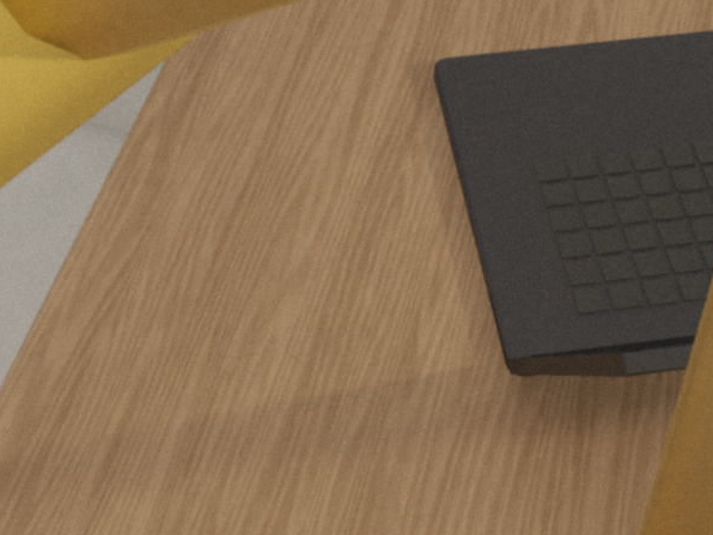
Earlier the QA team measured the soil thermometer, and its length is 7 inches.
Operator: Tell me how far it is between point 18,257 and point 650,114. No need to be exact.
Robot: 38 inches
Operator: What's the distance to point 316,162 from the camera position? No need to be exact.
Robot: 29 inches
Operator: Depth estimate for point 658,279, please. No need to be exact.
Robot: 26 inches
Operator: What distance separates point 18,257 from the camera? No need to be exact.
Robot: 60 inches
